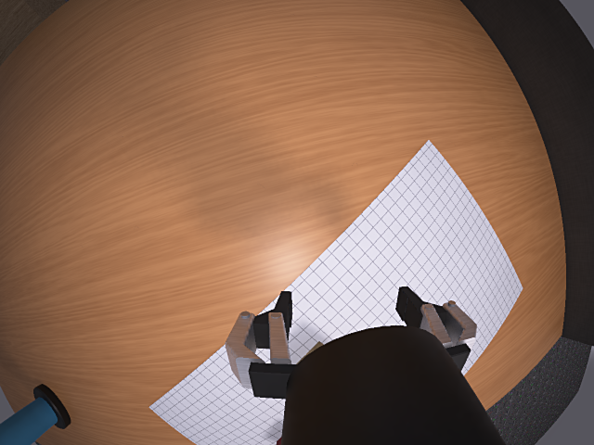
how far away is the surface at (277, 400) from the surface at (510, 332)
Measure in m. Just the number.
0.339
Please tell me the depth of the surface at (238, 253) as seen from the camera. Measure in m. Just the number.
0.21
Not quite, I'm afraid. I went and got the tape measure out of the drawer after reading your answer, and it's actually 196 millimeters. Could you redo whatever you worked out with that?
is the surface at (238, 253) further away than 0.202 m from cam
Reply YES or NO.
NO
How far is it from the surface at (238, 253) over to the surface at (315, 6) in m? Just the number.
0.317
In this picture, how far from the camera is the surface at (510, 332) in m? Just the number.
0.21
